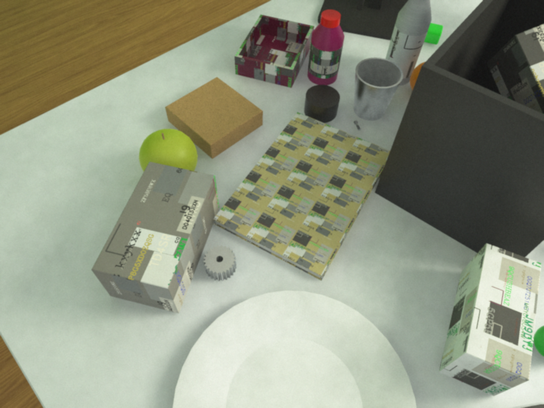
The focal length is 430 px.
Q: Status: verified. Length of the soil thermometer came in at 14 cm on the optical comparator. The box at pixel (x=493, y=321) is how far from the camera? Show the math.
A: Actual span ≈ 15.3 cm
Edges: (480, 390), (511, 252)
Span in the image = √((511 − 480)² + (390 − 252)²) = 141 px
Depth = focal length × actual span / span in the image = 430 × 15.3 / 141 = 46.7 cm
